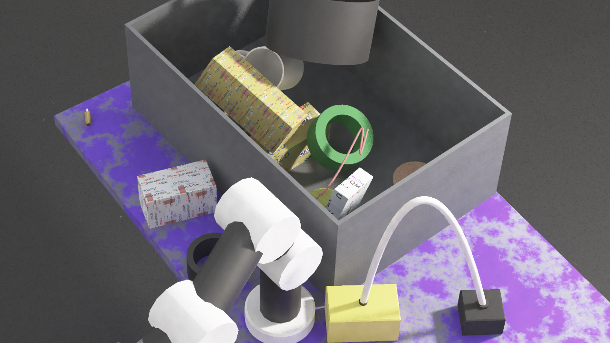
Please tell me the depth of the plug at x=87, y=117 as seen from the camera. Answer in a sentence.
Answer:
Relative to the camera, the plug at x=87, y=117 sits at a depth of 2.73 meters.
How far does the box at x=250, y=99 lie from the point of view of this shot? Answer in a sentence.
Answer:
The distance from the camera to the box at x=250, y=99 is 2.55 meters.
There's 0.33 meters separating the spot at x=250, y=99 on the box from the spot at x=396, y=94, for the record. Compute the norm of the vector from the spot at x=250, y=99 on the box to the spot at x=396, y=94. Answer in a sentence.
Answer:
The segment joining the spot at x=250, y=99 on the box and the spot at x=396, y=94 has a length of 0.33 meters.
